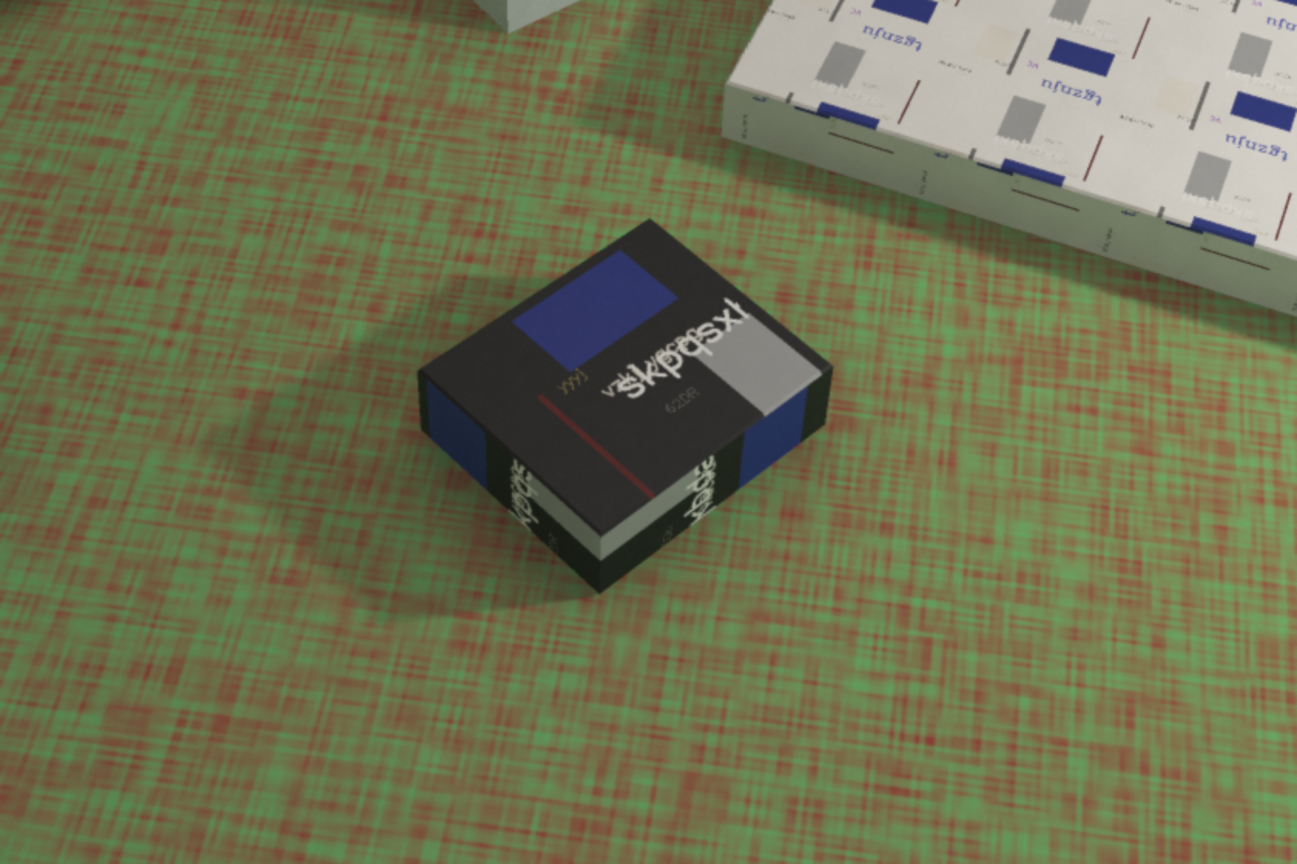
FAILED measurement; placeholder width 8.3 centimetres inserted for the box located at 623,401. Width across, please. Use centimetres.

8.5 centimetres

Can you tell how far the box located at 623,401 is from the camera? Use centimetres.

59.2 centimetres

